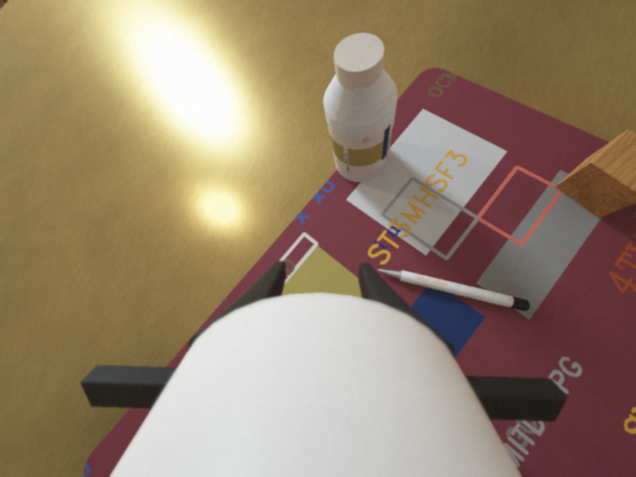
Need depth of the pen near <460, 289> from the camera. Approximately 21 cm
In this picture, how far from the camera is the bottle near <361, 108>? Approximately 17.6 cm
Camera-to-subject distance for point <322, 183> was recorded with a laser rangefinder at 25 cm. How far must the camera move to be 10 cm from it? 15 cm
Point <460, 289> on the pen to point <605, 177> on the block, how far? Approximately 12 cm
